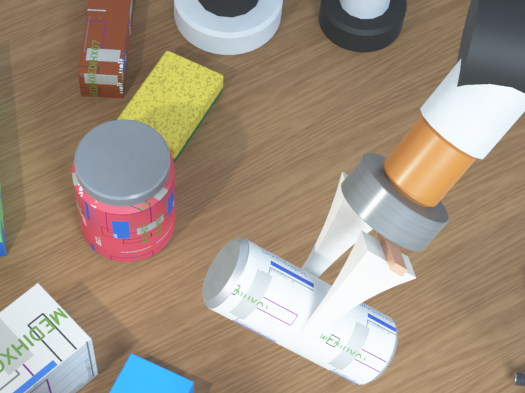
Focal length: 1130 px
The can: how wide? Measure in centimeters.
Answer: 5.2 cm.
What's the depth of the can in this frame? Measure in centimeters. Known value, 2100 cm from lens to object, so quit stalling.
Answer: Roughly 75 cm. The 2100 cm figure must have the wrong number or unit.
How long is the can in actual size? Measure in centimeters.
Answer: 14 cm.
